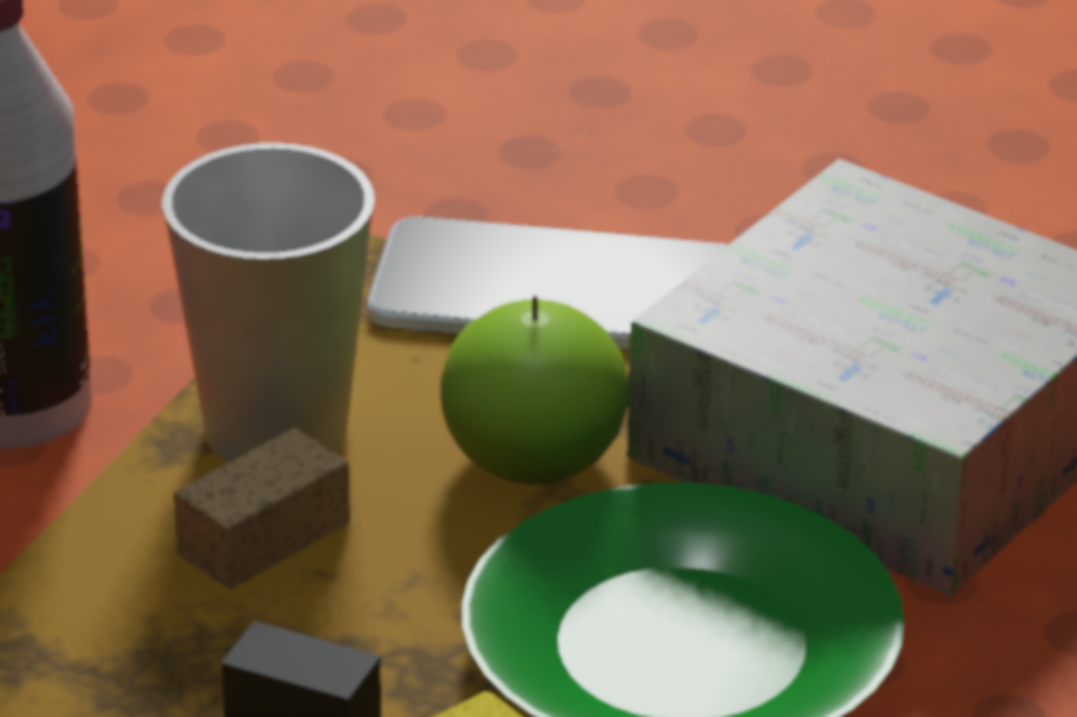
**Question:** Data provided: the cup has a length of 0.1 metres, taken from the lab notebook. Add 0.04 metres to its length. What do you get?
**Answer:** 0.14 metres

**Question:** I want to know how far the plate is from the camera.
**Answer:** 1.55 metres

